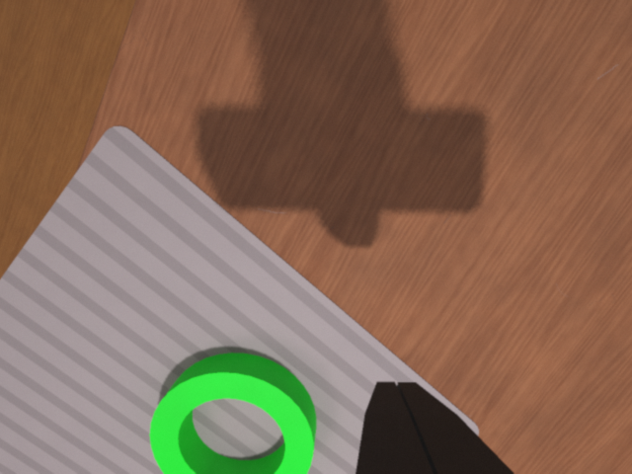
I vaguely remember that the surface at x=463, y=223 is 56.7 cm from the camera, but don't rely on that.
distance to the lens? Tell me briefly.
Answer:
23.2 cm, roughly.
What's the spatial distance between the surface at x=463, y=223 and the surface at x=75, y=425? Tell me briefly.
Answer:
Roughly 33.1 cm in a straight line.
